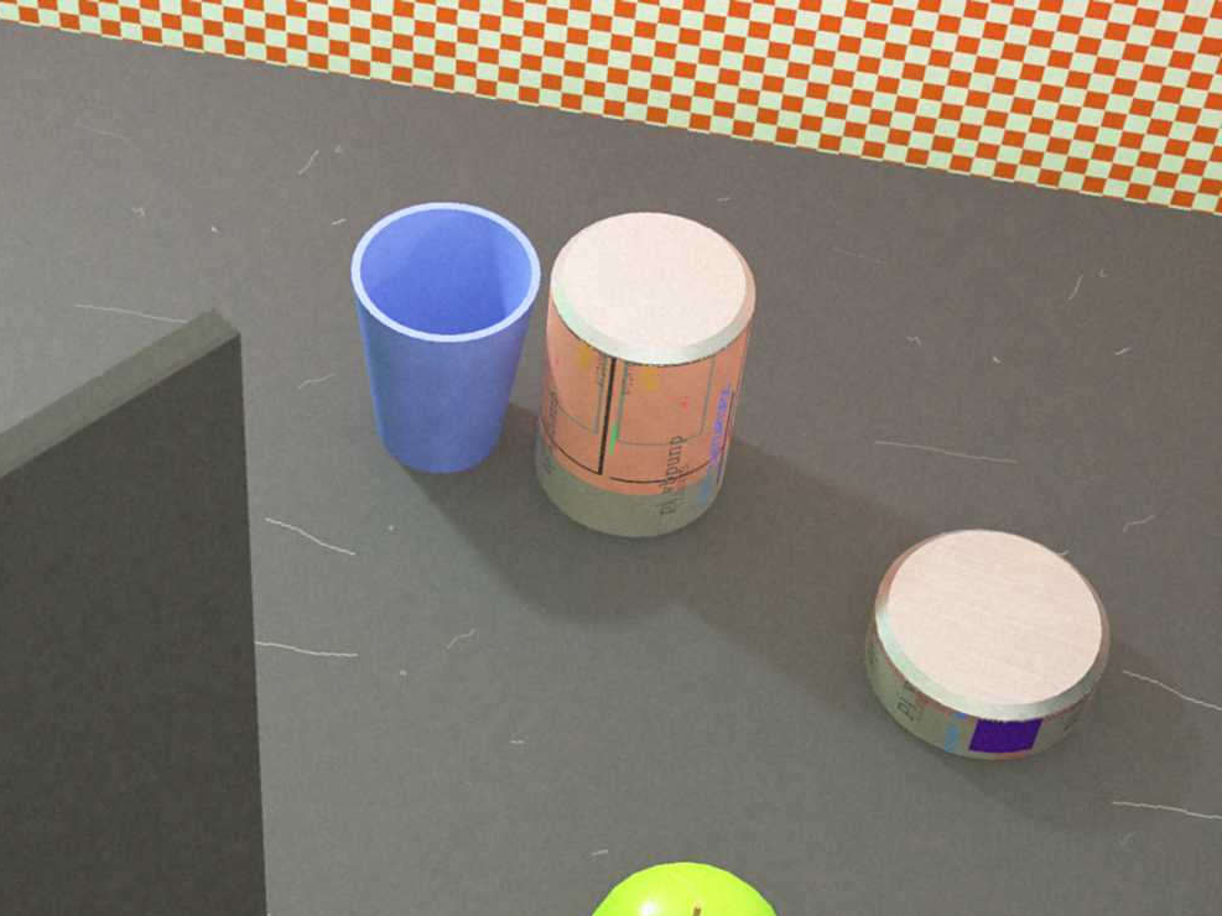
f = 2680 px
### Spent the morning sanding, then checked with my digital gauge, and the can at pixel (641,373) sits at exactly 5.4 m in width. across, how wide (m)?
Roughly 0.071 m. The 5.4 m figure must have the wrong number or unit.

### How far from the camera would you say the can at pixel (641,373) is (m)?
Its depth is about 0.95 m.

